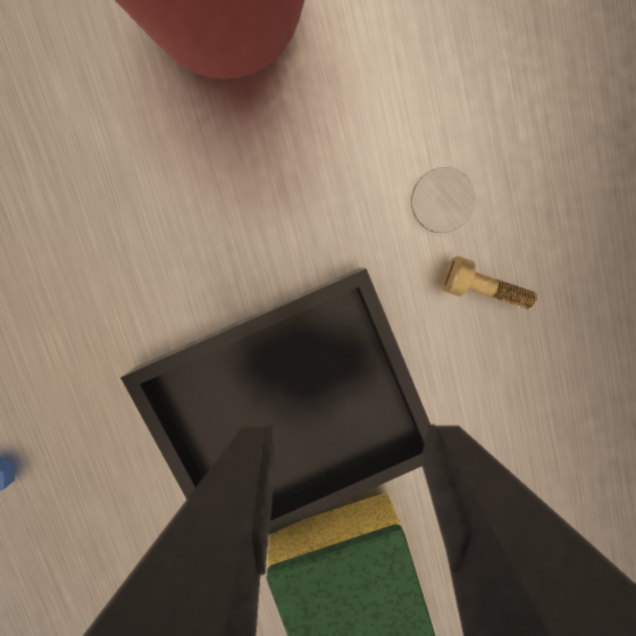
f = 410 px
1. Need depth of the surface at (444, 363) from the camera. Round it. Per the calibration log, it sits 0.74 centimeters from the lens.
About 18 centimeters, going by the photo. Is 0.74 centimeters a typo?
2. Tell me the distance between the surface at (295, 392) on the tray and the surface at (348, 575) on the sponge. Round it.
7 centimeters.
